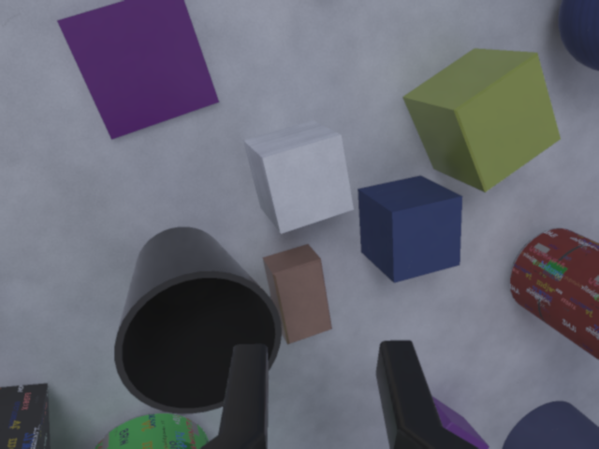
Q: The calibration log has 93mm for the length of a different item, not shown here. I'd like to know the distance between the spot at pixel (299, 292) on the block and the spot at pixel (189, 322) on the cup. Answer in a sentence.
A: The distance from the spot at pixel (299, 292) on the block to the spot at pixel (189, 322) on the cup is 63mm.
